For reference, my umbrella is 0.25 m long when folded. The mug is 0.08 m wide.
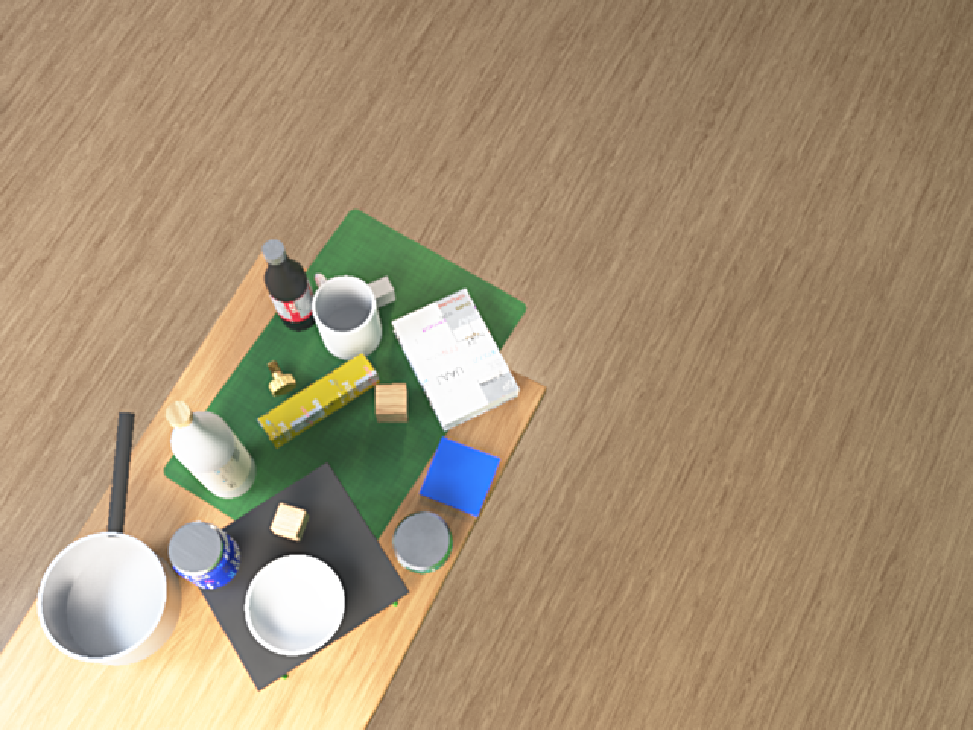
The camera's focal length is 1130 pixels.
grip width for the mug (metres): 0.08
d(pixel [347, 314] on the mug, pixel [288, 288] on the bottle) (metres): 0.14
